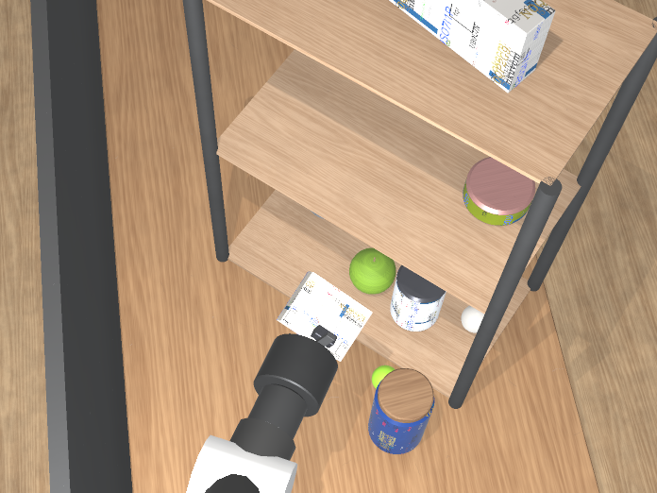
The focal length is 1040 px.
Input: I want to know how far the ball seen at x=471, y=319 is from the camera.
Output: 1.54m
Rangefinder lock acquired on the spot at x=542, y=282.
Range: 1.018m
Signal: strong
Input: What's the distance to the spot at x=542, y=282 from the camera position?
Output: 1.018m
